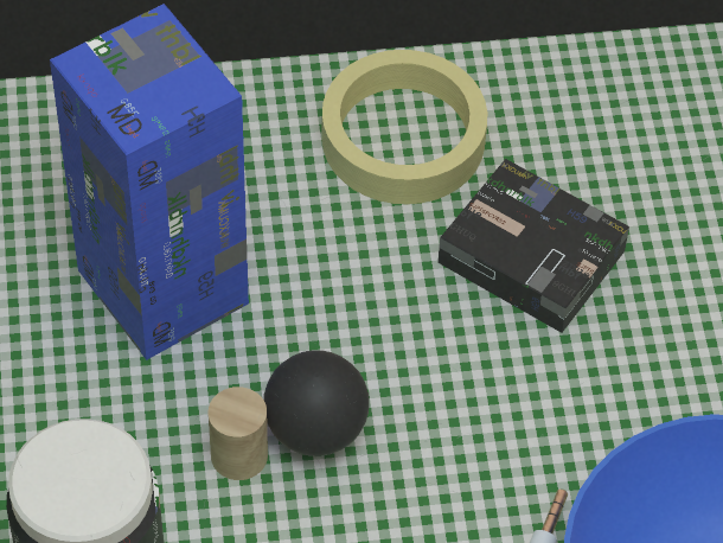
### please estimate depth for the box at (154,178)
1.21 meters

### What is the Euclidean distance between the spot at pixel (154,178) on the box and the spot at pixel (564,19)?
0.63 meters

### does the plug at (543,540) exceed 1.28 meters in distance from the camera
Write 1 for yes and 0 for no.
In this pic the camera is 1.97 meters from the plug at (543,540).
1

